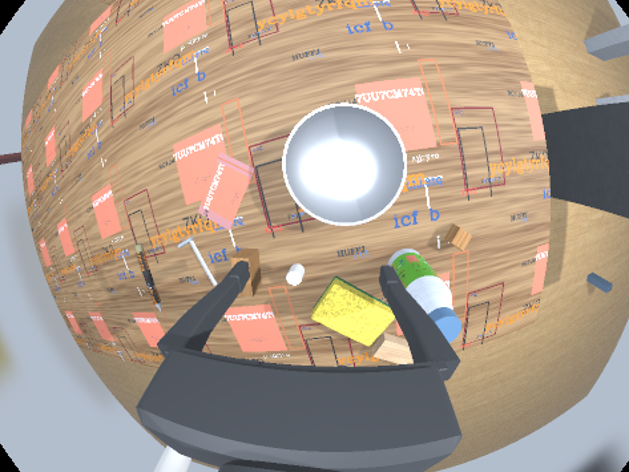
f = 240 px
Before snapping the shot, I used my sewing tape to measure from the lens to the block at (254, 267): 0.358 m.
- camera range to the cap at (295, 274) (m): 0.347
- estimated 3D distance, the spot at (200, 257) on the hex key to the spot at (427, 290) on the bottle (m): 0.362
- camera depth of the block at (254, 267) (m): 0.358
